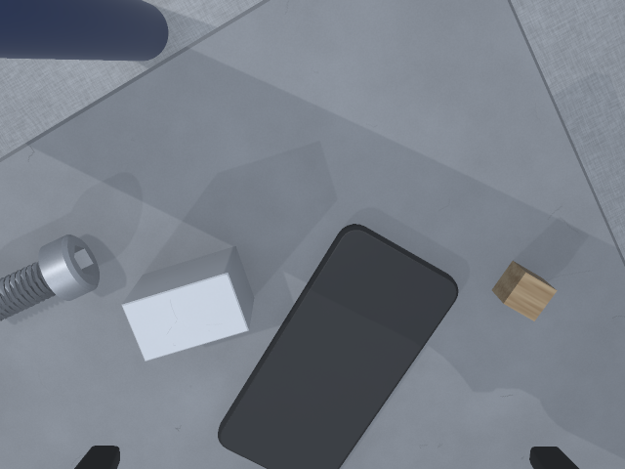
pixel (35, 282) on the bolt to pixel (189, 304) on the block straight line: 81 millimeters.
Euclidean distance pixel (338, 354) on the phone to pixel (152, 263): 111 millimeters.
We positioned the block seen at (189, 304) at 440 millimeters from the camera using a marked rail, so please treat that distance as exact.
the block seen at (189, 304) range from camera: 440 millimeters.
